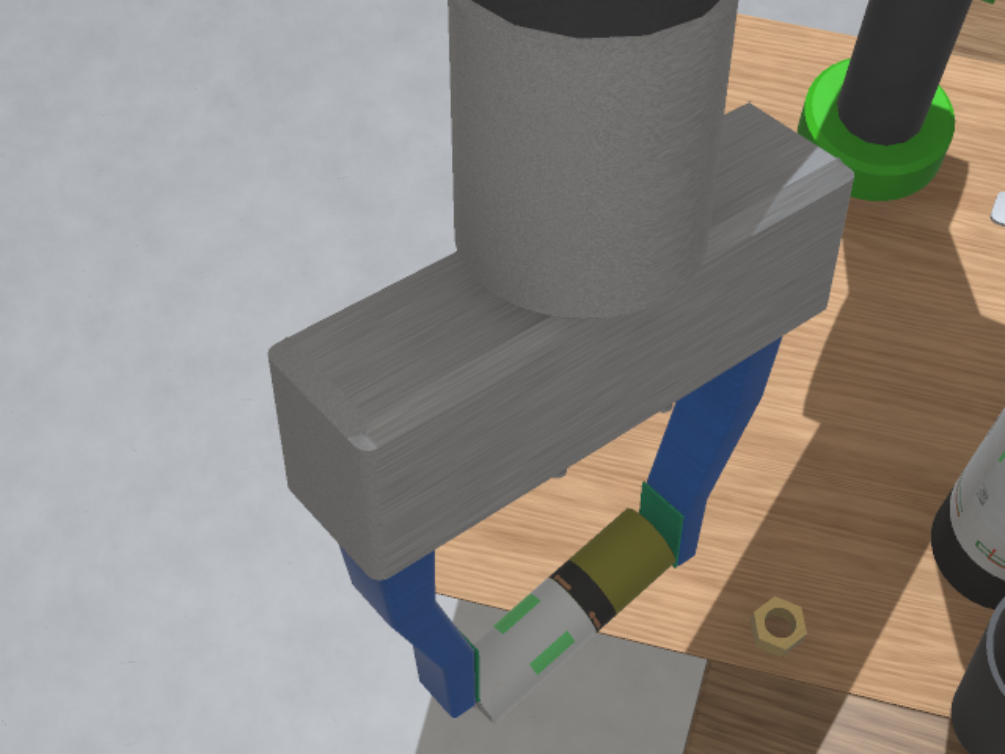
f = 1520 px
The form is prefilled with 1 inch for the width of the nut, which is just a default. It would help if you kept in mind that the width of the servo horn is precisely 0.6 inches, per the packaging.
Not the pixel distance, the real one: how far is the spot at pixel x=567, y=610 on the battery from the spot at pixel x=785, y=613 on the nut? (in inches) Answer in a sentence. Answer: I'd say 16.2 inches.
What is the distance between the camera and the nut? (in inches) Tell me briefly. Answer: 31.8 inches.
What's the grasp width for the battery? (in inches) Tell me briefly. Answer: Close to 0.8 inches.
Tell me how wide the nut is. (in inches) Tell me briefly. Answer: 1.1 inches or so.
